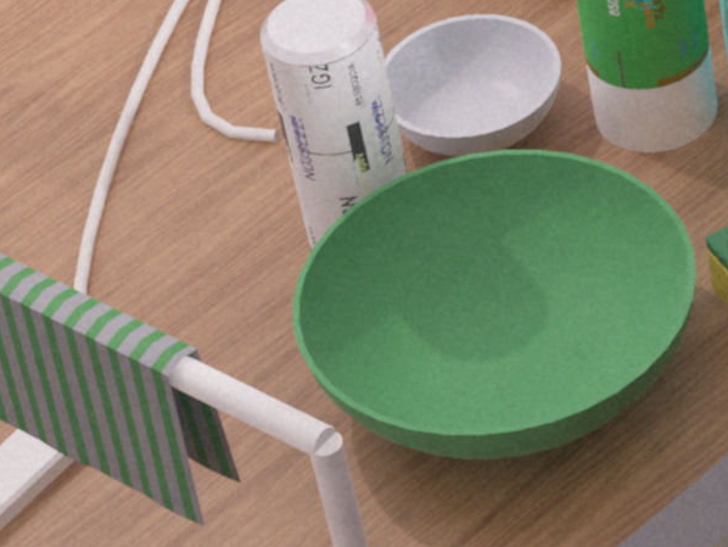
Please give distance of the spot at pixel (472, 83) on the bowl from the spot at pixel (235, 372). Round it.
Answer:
Around 21 cm.
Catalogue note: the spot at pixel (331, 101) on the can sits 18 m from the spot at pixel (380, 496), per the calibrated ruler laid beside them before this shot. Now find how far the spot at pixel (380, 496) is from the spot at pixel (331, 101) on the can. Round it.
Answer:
About 18 cm, going by the photo. Is 18 m a typo?
